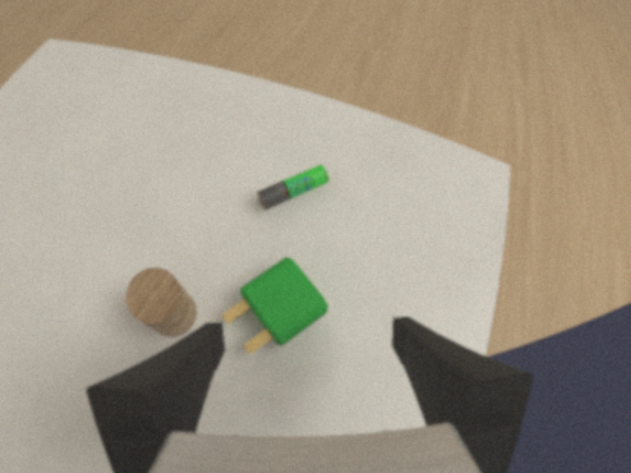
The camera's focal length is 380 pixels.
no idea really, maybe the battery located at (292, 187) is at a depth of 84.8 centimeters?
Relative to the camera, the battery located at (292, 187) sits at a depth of 25 centimeters.
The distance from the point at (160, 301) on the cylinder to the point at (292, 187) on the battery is 11.5 centimeters.
